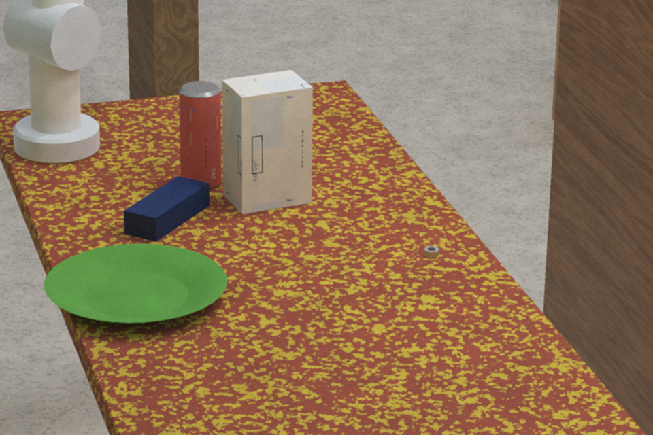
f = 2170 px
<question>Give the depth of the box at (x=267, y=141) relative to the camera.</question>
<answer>270 cm.</answer>
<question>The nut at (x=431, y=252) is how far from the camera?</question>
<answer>261 cm.</answer>
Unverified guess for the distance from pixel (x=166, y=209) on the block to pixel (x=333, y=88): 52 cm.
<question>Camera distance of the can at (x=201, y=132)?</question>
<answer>275 cm.</answer>
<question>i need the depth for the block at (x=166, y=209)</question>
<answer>266 cm.</answer>
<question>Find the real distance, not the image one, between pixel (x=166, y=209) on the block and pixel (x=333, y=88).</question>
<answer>55 cm.</answer>
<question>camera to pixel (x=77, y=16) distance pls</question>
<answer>281 cm.</answer>
